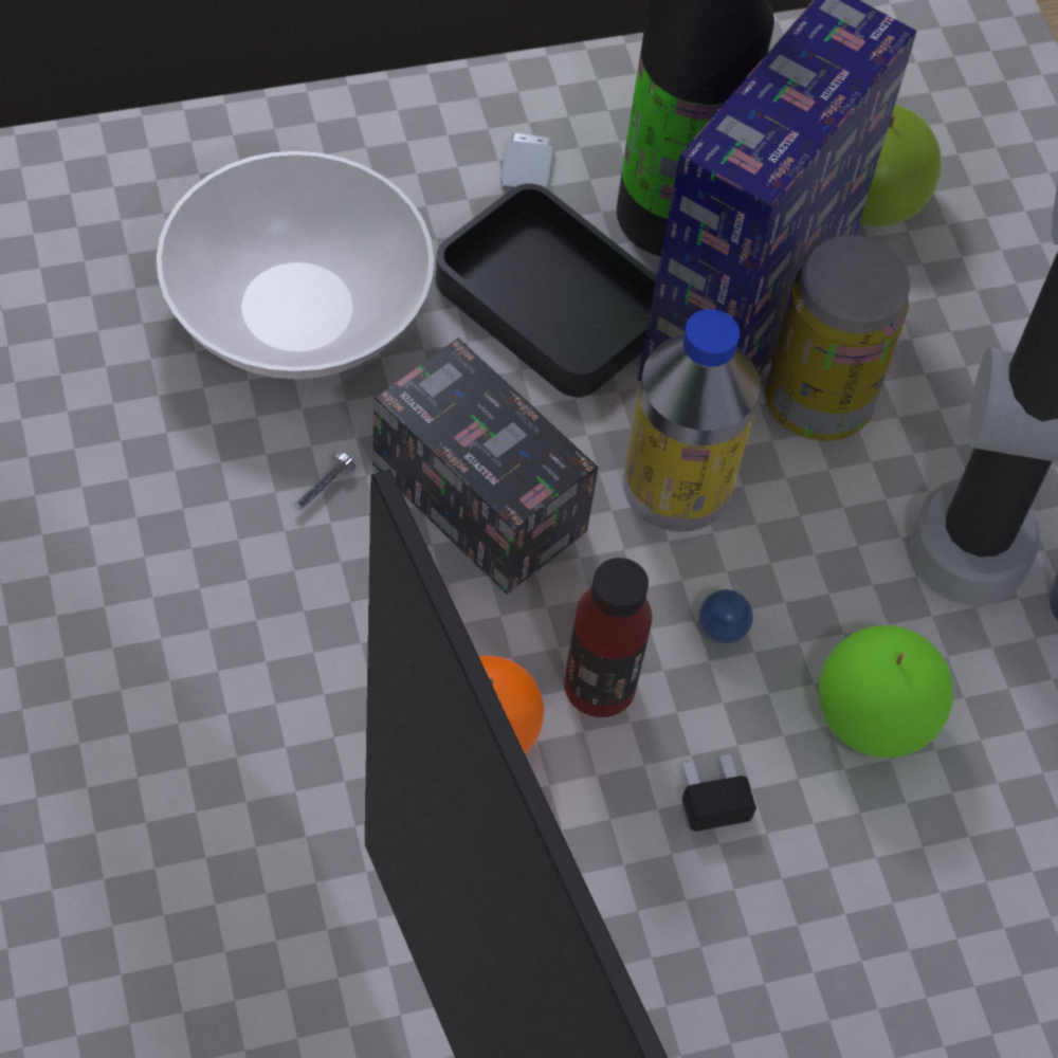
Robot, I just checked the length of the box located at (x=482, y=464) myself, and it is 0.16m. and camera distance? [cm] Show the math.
Real span = 16.0 cm (as stated)
Edges: (397, 381), (567, 545)
Span in pixels = √((567 − 397)² + (545 − 381)²) = 236 px
Focal length ≈ 2320 px
Depth = focal length × real span ÷ span in pixels = 2320 × 16.0 ÷ 236 = 157.3 cm
